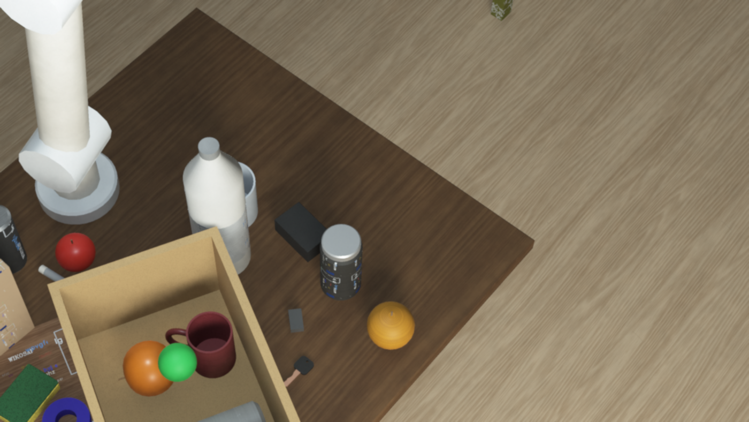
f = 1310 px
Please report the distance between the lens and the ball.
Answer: 6.2 ft
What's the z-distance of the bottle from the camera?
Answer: 6.3 ft
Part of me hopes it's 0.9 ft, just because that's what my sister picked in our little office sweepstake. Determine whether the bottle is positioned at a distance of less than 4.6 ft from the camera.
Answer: no
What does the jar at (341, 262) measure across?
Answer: 0.2 ft
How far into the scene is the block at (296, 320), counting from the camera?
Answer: 6.8 ft
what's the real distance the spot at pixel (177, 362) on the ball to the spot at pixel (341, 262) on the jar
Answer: 0.9 ft
